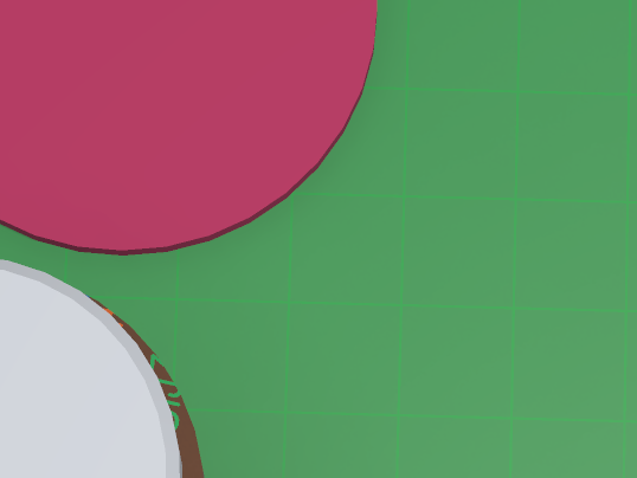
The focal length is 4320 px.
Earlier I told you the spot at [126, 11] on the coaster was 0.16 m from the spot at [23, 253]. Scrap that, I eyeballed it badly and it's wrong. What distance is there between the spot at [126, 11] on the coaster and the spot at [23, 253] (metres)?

0.048

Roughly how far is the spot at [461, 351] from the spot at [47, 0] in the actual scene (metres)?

0.098

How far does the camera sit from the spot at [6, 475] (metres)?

0.648

